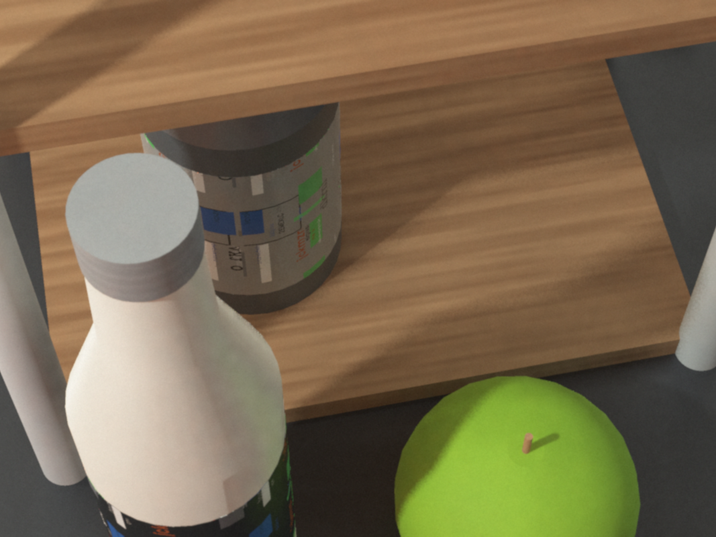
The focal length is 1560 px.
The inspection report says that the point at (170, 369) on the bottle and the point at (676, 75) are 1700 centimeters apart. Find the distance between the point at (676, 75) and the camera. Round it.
66 centimeters

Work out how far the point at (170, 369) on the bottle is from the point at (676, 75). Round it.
1700 centimeters can't be right. It looks like about 35 centimeters.

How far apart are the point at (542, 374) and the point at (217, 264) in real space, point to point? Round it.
13 centimeters

